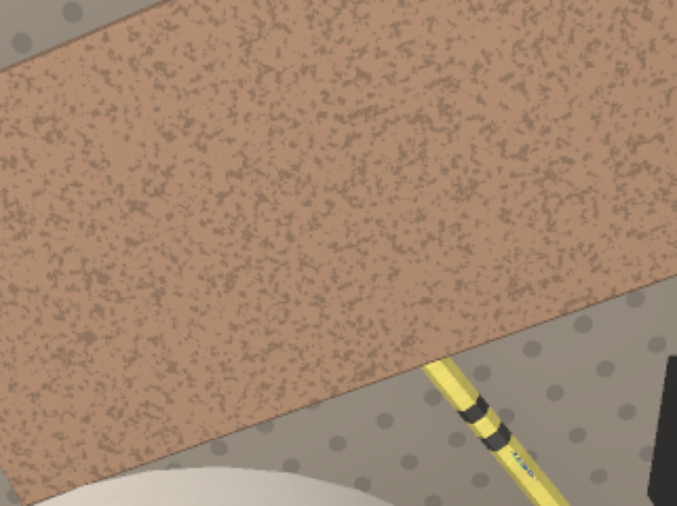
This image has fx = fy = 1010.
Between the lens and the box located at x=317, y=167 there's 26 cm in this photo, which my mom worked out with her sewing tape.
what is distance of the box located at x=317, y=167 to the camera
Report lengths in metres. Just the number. 0.26
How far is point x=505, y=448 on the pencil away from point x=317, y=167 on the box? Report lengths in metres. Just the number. 0.168
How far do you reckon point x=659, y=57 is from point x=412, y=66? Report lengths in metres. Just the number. 0.061
